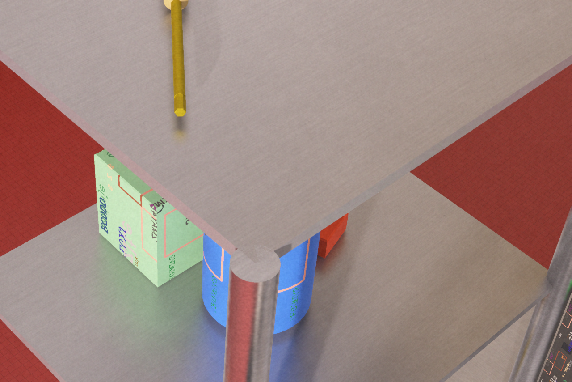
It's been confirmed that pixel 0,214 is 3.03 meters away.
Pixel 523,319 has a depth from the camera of 1.36 meters.
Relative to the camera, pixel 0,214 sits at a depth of 3.03 meters.
